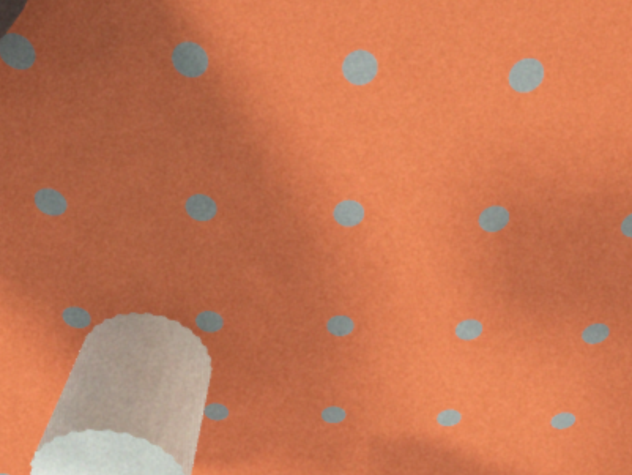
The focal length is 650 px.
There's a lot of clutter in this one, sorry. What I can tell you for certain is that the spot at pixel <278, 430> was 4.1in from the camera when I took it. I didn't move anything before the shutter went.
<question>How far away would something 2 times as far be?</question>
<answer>8.2in</answer>
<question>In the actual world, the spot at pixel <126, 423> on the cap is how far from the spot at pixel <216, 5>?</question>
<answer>~1.9in</answer>
